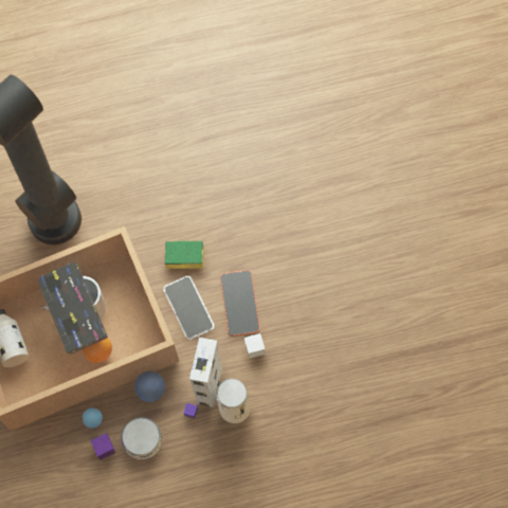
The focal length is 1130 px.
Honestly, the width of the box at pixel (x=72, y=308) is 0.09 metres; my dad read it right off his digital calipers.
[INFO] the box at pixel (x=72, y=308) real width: 0.09 metres
